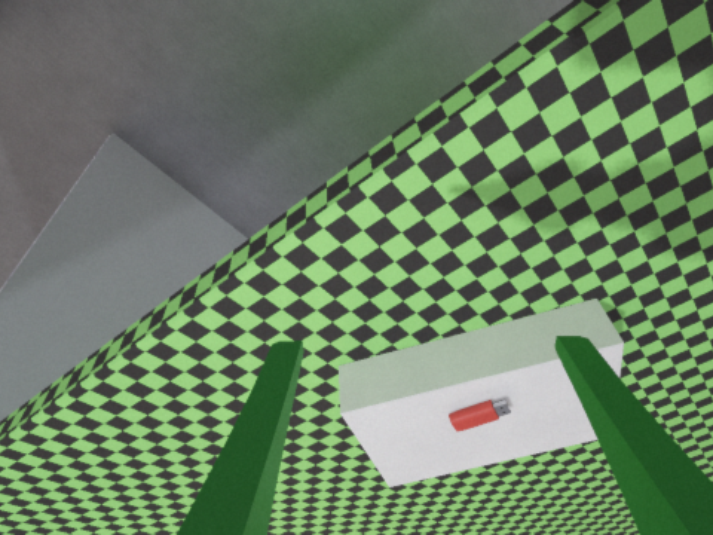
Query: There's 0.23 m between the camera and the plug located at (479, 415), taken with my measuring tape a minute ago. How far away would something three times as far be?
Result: That comes to 0.69 m.
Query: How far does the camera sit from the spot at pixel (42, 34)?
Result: 0.783 m.
